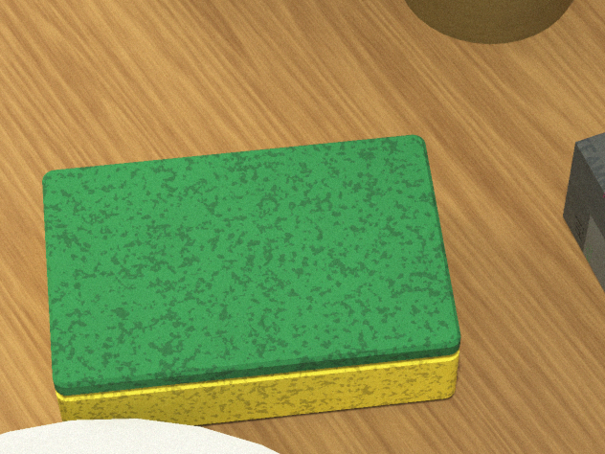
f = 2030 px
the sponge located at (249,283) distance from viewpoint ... 53.4 cm.
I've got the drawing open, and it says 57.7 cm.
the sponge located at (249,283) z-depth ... 57.7 cm.
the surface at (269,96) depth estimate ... 65.5 cm.
